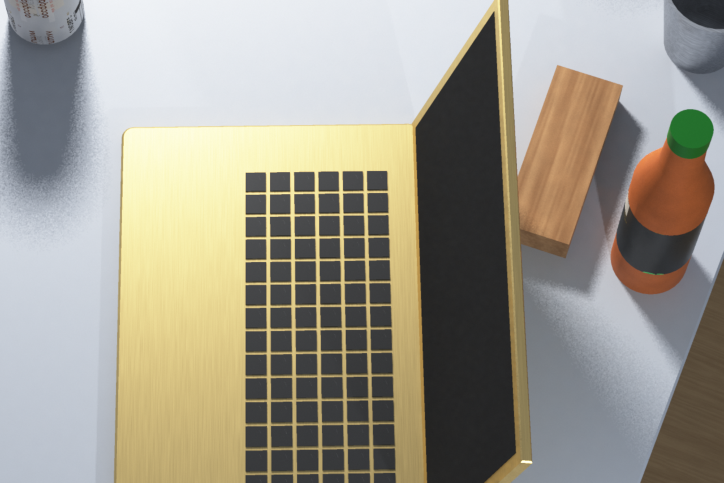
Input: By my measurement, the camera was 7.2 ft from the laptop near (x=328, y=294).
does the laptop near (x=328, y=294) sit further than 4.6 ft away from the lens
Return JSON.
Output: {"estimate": true}
